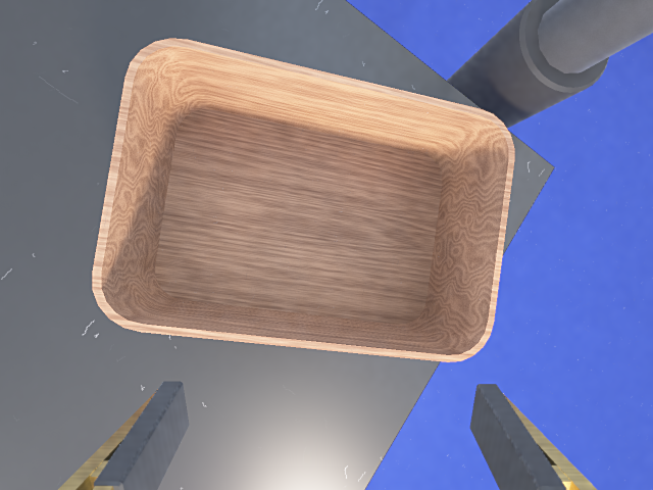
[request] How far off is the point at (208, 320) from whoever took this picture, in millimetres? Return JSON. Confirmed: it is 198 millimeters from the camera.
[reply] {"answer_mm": 198}
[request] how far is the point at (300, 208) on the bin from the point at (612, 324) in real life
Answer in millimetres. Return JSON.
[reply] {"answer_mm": 1385}
